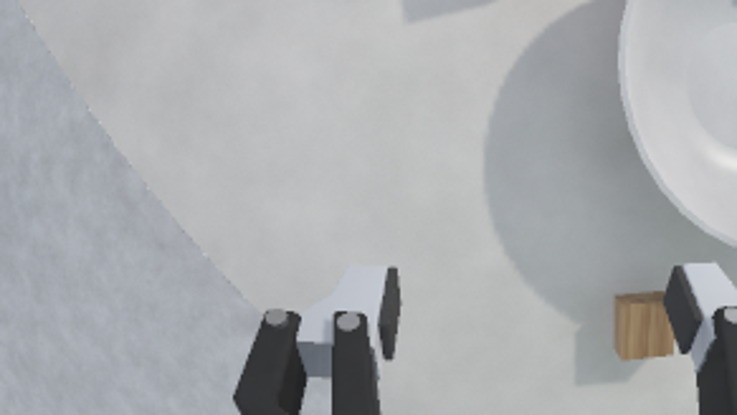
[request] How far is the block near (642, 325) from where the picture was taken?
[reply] Its depth is about 232 millimetres.
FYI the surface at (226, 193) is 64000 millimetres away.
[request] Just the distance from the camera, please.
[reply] It looks closer to 295 millimetres, so I'd double-check that 64000 millimetres.
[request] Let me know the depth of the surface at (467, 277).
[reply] The surface at (467, 277) sits about 268 millimetres away.
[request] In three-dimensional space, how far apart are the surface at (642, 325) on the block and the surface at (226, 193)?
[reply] About 224 millimetres.
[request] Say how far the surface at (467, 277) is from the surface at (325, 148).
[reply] 97 millimetres
